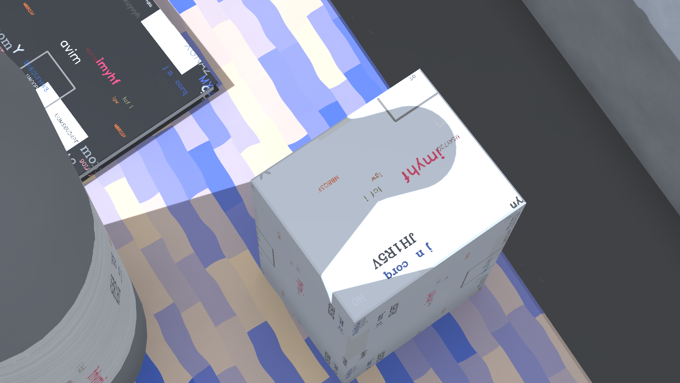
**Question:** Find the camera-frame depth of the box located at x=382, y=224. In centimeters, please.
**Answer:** It's about 47.3 cm away.

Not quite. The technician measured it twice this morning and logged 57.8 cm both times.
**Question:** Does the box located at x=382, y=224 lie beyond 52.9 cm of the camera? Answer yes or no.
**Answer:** yes

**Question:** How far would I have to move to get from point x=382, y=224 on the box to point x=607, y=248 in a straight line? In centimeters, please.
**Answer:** Straight line: 99.3 cm.

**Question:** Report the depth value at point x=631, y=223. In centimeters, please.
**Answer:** 153.6 cm from the camera.

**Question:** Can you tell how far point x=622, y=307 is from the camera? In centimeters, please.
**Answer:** 150.3 cm from the camera.

